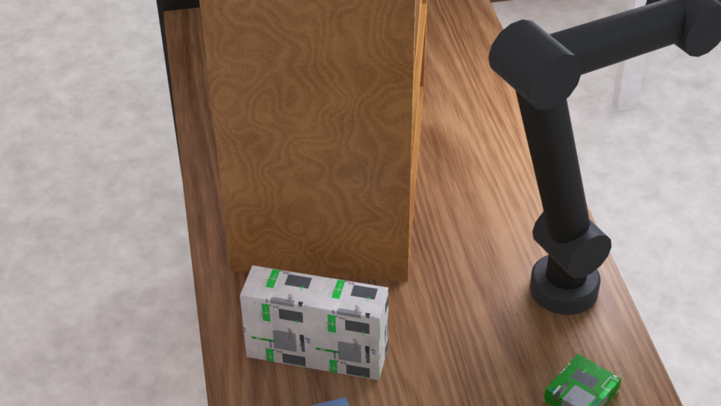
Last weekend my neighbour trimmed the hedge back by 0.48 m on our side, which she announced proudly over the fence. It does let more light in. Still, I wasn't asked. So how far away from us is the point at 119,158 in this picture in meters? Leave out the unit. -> 3.2
